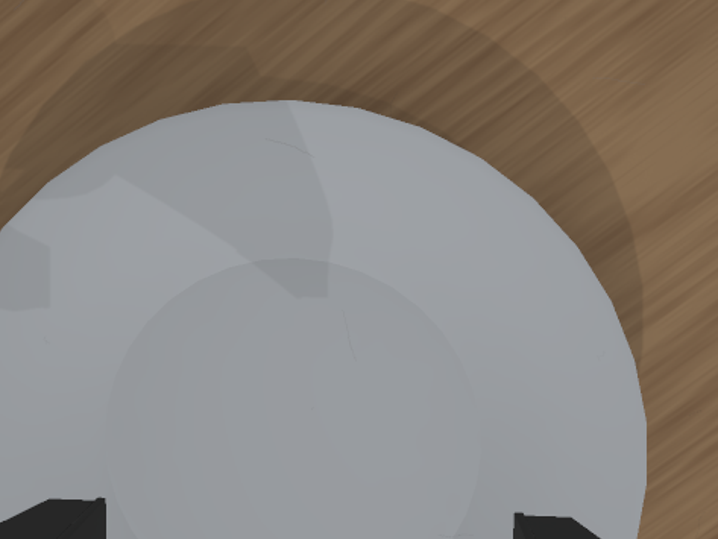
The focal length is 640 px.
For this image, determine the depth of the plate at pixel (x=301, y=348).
202 millimeters

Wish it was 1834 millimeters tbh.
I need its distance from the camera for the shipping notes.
202 millimeters

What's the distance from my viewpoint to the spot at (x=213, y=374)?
204 millimeters

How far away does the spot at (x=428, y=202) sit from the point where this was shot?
185 millimeters

